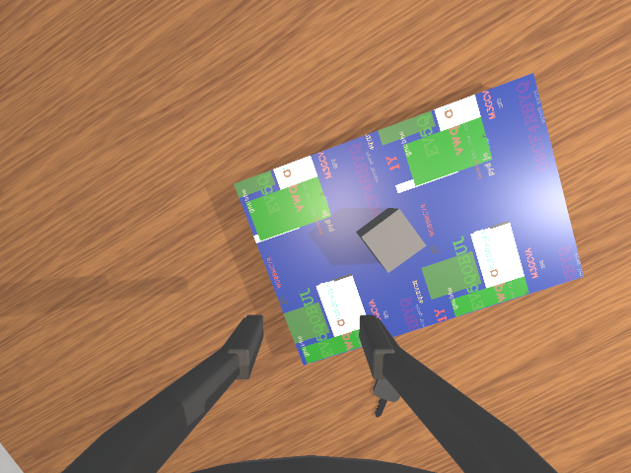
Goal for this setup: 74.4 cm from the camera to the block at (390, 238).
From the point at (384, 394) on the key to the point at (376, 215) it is 16.5 cm.
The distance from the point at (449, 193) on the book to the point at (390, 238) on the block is 6.5 cm.
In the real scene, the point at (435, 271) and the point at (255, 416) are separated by 21 cm, point to point.
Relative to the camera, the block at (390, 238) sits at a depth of 18.1 cm.
